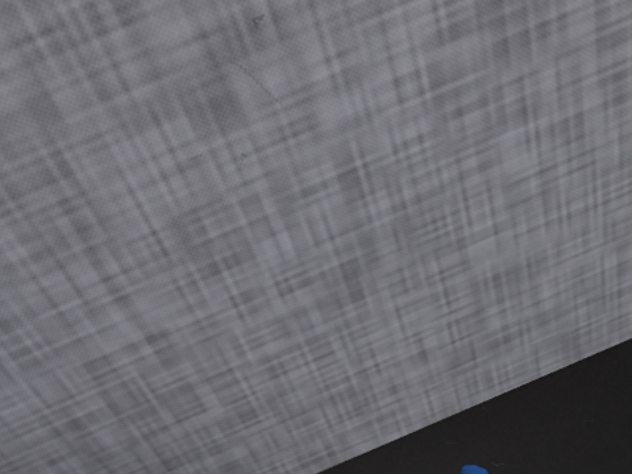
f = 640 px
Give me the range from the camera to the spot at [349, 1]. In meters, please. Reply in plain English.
Maybe 0.08 m.
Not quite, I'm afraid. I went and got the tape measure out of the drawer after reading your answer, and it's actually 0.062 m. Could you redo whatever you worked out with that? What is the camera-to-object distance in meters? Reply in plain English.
I'll go with the given 0.062 m.
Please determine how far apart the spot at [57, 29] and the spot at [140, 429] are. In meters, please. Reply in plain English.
I get 0.052 m.
